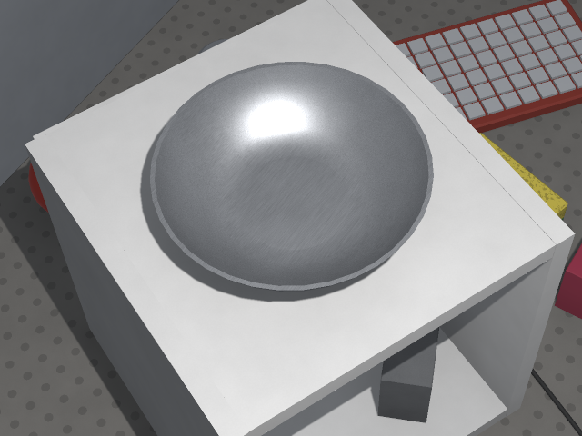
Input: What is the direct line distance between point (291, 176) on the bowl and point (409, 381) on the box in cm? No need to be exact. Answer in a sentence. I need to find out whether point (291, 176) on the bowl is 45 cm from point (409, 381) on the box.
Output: As the crow flies, point (291, 176) on the bowl to point (409, 381) on the box is 21 cm.
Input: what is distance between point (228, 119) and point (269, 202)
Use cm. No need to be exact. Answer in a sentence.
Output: The Euclidean distance from point (228, 119) to point (269, 202) measures 6 cm.
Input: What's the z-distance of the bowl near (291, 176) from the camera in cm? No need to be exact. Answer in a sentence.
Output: The distance between the lens and the bowl near (291, 176) is 78 cm.
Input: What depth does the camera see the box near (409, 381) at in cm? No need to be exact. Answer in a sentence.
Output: Seen from the camera, the box near (409, 381) lies at a depth of 90 cm.
